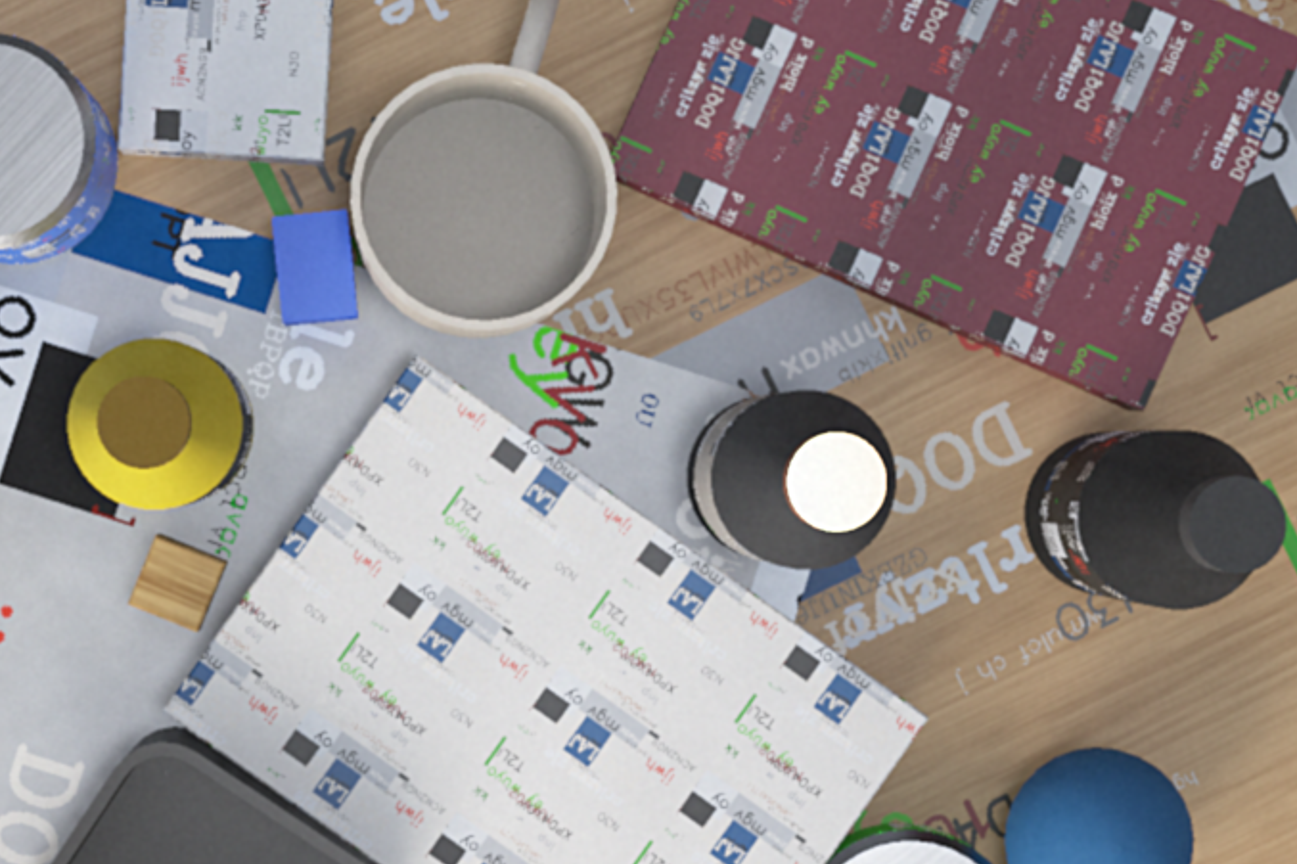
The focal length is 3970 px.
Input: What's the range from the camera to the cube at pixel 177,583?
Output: That's 1.43 meters.
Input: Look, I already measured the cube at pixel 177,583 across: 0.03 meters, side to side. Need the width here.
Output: 0.03 meters wide.
